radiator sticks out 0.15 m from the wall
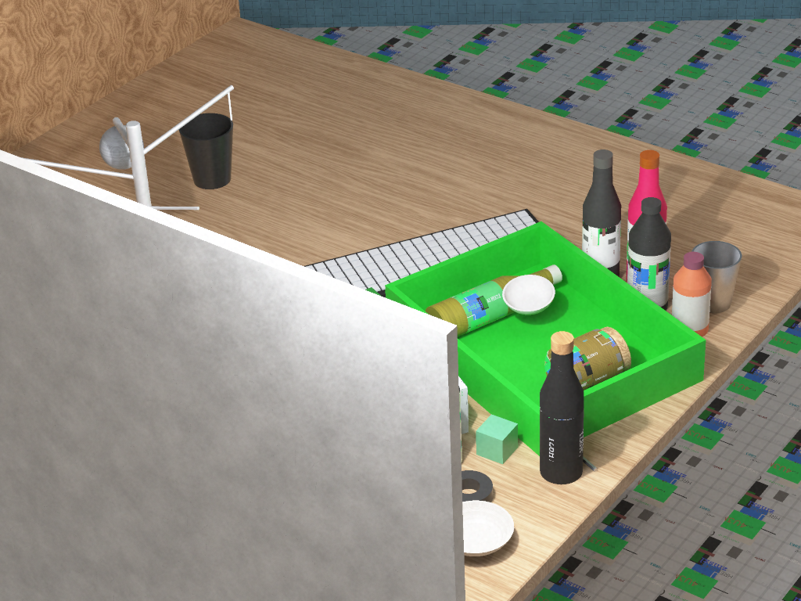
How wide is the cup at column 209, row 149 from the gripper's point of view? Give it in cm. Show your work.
Depth ≈ 284.5 cm
Endpoints: (184, 151), (231, 151)
Span in the image = 231 − 184 = 47 px
Focal length ≈ 1900 px
True span = depth × span in the image / focal length = 284.5 × 47 / 1900 = 7.0 cm
